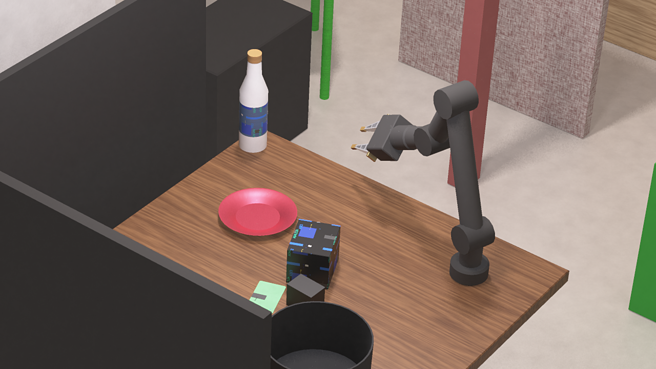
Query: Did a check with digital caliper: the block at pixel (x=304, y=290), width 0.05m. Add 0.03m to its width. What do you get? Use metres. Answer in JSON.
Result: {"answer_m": 0.08}
